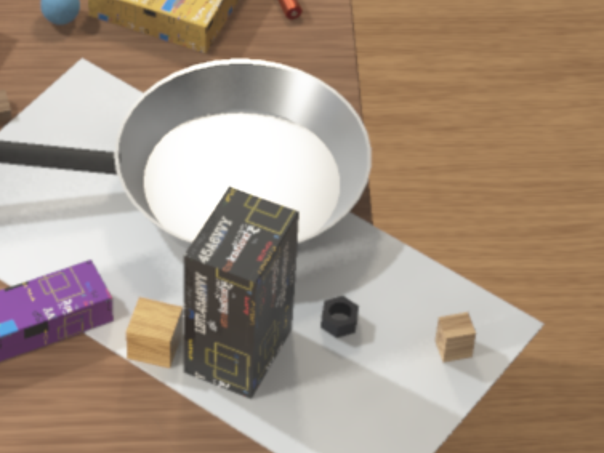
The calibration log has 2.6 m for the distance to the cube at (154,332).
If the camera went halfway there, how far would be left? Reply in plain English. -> That comes to 1.3 m.
